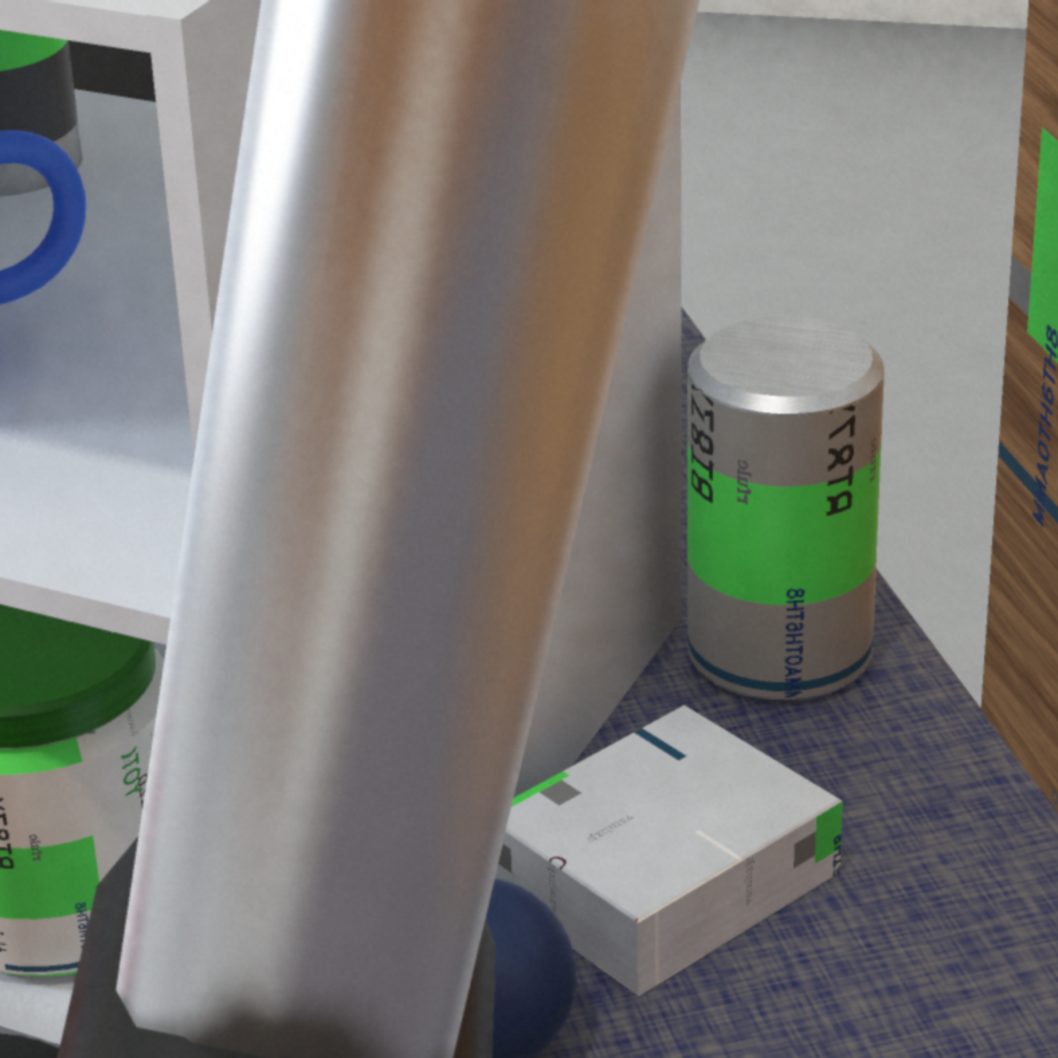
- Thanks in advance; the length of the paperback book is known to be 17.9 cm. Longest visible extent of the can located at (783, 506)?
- 13.3 cm
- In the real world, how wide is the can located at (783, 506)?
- 6.4 cm
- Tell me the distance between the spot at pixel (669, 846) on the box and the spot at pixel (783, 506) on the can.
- 13.3 cm
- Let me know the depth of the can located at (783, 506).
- 92.4 cm
